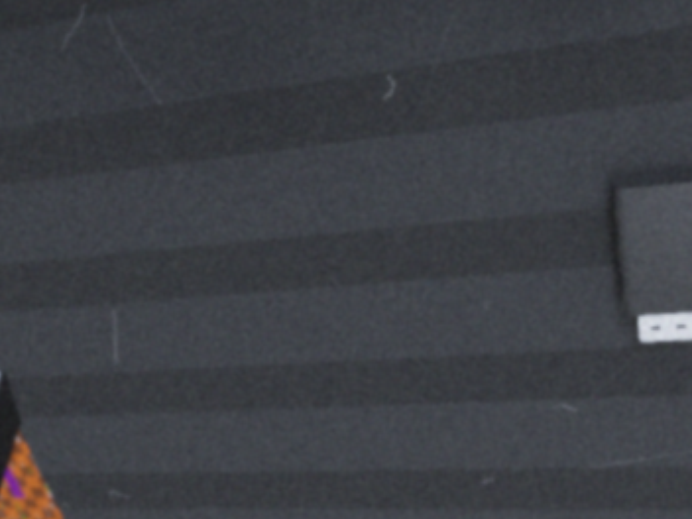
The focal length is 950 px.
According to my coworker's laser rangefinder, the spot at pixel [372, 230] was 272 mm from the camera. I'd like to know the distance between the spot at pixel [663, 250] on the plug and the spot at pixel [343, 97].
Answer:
About 92 mm.
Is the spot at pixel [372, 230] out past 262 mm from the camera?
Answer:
Yes.
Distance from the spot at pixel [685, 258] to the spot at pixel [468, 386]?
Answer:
About 78 mm.
